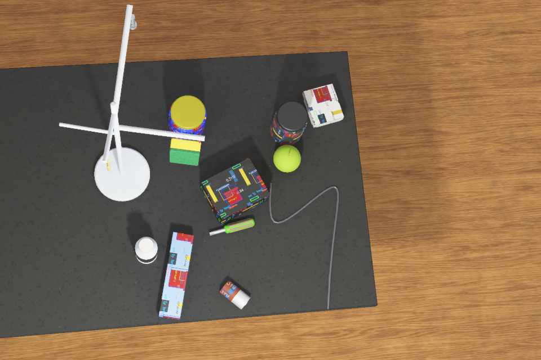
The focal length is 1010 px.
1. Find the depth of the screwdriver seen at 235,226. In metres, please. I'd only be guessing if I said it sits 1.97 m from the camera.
2.23 m
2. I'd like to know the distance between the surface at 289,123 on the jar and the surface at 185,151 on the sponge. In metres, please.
0.35 m
